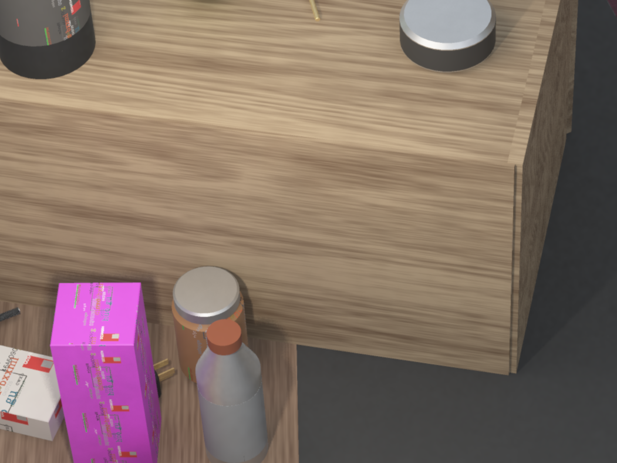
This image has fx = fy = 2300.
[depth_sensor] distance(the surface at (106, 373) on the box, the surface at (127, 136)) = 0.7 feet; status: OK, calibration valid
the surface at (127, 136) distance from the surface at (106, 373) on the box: 0.7 feet
